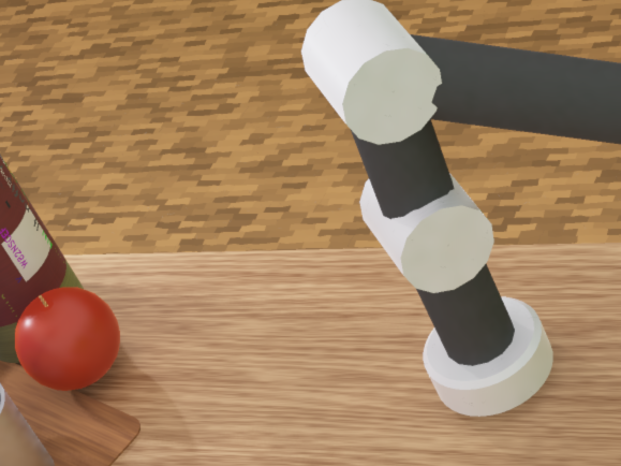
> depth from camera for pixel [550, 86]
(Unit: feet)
4 ft
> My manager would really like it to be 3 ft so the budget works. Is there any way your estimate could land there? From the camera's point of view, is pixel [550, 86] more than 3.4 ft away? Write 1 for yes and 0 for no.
1
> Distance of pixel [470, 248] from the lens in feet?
4.2 ft
